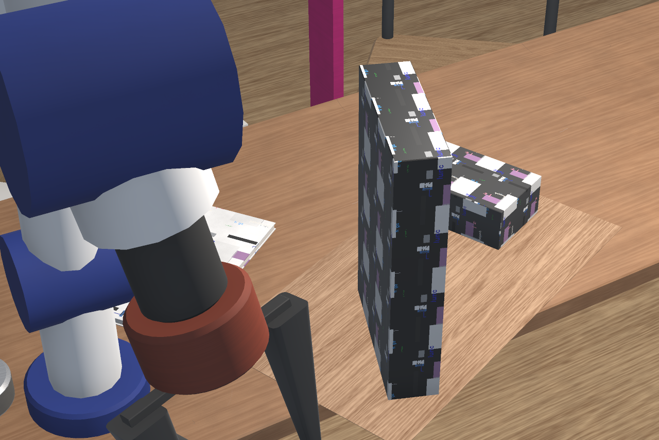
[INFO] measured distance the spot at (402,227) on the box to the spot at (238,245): 39.6 cm.
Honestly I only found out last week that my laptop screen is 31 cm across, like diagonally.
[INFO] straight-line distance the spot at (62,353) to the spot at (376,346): 34.9 cm.
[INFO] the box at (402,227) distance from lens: 118.4 cm.
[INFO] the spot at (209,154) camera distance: 61.2 cm.
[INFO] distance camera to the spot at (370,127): 125.7 cm.
